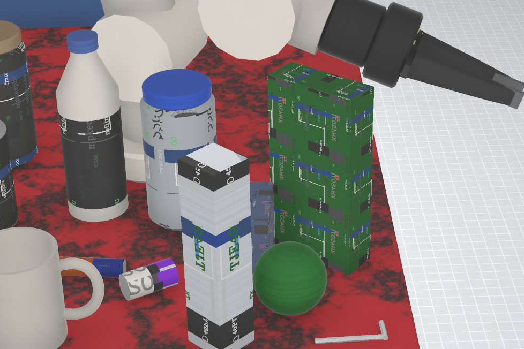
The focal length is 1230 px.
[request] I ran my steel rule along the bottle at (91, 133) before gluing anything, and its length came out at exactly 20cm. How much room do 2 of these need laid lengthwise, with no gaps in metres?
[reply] 0.4 meters.
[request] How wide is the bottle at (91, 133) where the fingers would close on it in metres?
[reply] 0.061 meters.
